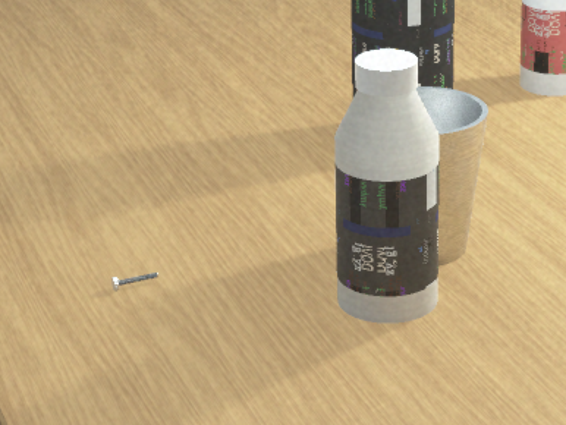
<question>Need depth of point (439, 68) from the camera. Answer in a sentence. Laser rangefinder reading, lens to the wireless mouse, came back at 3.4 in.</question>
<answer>The z-distance from the camera to point (439, 68) is 40.6 in.</answer>
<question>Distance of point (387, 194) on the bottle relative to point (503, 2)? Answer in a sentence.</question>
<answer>As the crow flies, point (387, 194) on the bottle to point (503, 2) is 20.1 in.</answer>
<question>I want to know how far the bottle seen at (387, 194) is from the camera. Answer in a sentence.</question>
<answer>Along the camera's viewing axis, the bottle seen at (387, 194) is 32.5 in out.</answer>
